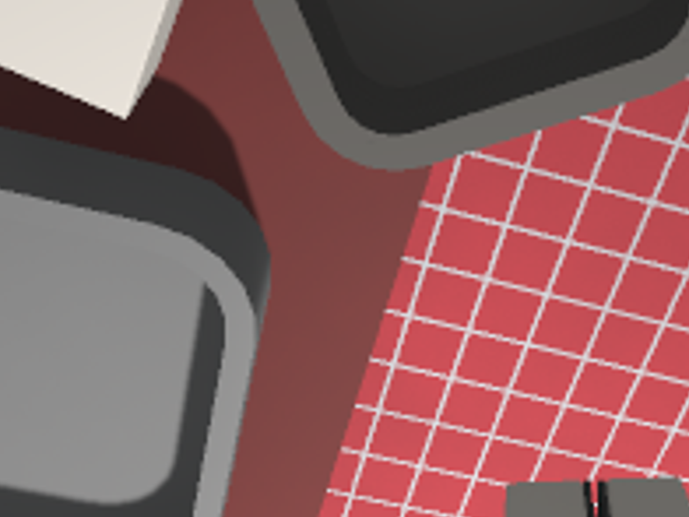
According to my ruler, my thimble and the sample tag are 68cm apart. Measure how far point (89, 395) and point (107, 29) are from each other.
10.7cm
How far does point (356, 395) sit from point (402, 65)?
8.8cm
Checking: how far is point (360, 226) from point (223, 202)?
3.1cm
